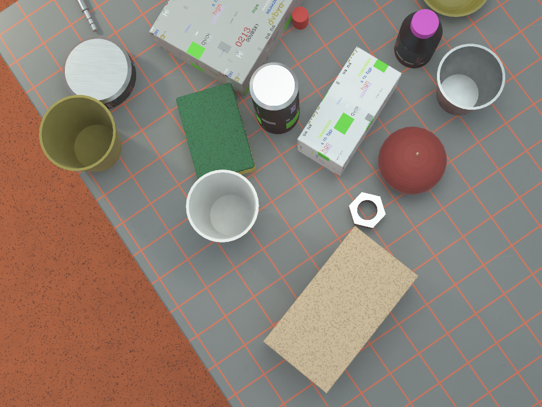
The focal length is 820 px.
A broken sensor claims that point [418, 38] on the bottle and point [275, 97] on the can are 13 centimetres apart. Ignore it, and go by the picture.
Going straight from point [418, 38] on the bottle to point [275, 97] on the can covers 18.5 centimetres.
